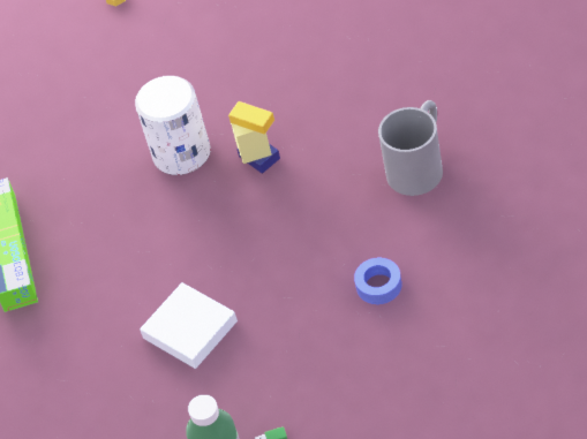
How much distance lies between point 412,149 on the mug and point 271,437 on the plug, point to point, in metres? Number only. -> 0.38
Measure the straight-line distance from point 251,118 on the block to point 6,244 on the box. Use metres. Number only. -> 0.33
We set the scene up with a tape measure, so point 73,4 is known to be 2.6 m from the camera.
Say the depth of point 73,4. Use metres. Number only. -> 2.6
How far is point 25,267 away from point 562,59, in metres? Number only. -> 0.72
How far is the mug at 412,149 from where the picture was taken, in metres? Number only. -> 2.24
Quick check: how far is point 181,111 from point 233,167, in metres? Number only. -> 0.12
